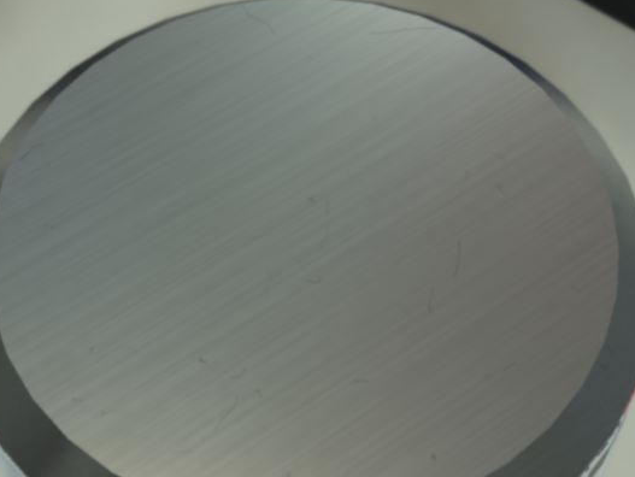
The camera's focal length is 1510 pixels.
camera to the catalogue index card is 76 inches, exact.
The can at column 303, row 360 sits 5 inches from the camera.
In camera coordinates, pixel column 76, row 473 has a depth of 5 inches.
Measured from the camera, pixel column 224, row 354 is 5 inches away.
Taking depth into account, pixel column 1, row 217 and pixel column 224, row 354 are 1 inch apart.
